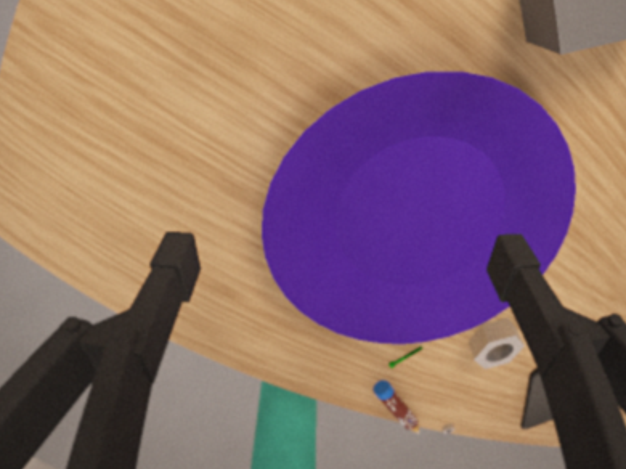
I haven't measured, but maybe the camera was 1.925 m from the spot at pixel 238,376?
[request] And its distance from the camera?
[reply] The depth is 1.494 m.
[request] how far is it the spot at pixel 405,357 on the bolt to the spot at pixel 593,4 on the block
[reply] My estimate is 0.282 m.
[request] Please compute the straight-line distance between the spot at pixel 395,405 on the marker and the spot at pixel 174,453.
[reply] My estimate is 2.324 m.
